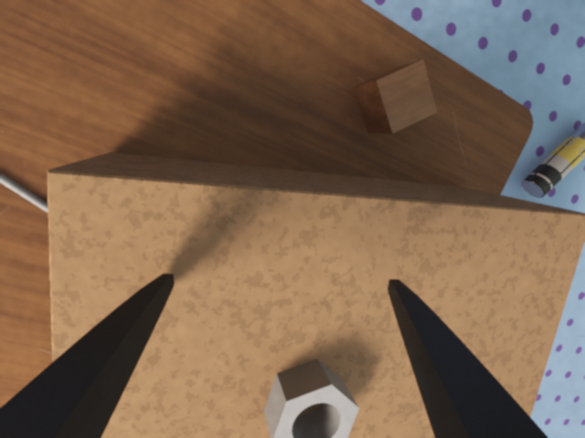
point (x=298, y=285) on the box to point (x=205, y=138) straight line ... 111 mm
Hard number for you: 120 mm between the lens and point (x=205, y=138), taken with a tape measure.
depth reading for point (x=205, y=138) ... 120 mm
